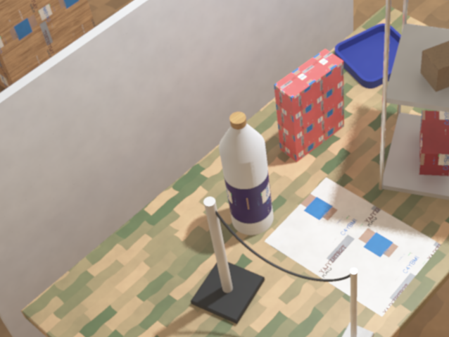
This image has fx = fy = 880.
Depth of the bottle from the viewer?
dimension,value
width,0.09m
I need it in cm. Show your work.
True size = 9.0 cm (from the question)
Edge pixels: (223, 176), (267, 170)
Apparent size = √((267 − 223)² + (176 − 170)²) = 44 px
Depth = focal length × true size ÷ apparent size = 880 × 9.0 ÷ 44 = 180.0 cm
